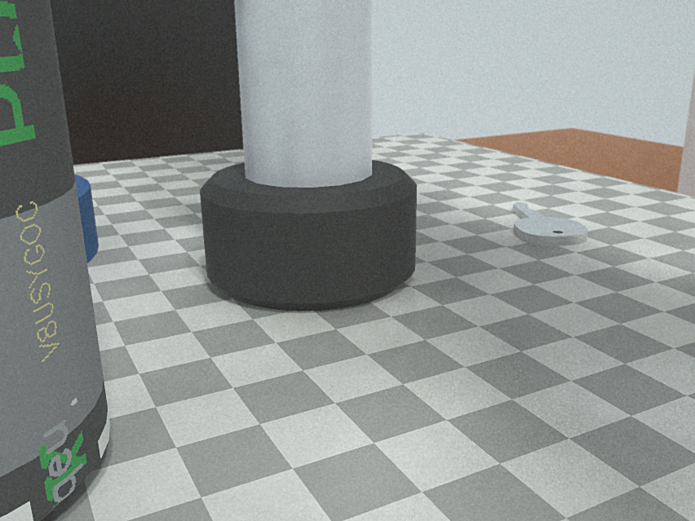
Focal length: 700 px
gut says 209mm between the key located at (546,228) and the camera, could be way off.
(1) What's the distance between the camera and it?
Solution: 273mm
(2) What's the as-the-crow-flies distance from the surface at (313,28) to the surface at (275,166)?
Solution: 40mm
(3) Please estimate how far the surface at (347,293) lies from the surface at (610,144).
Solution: 5575mm
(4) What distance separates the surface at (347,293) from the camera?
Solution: 204mm
